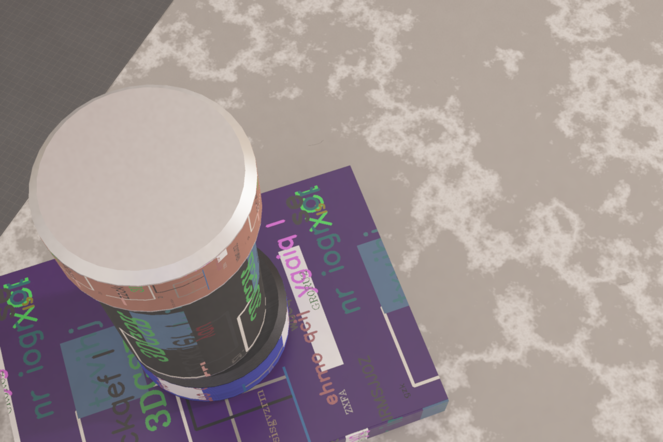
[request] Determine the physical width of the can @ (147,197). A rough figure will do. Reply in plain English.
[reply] roughly 8 centimetres
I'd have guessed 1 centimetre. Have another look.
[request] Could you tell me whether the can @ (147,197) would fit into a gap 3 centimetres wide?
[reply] No.
